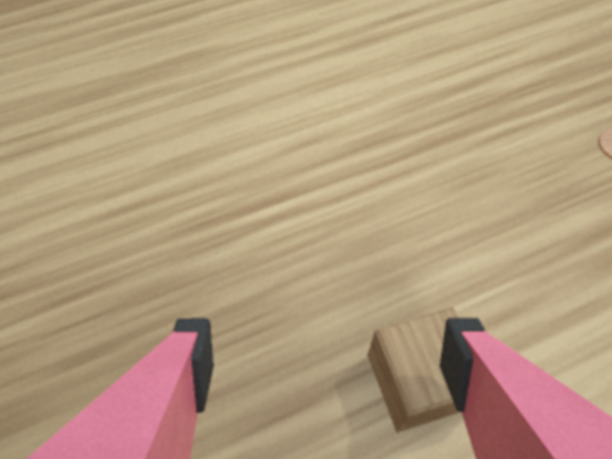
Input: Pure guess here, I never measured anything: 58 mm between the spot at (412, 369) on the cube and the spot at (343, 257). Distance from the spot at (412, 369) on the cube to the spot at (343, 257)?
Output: 67 mm
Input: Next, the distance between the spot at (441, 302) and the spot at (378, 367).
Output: 44 mm
